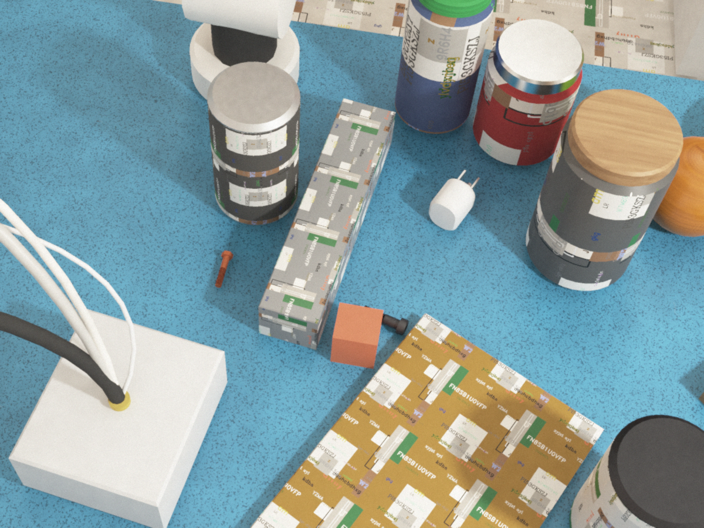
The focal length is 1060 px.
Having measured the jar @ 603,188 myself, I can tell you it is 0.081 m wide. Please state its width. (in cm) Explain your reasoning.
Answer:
Physical size = 8.1 cm (your figure)
No estimate is needed, so the answer is 8.1 cm.
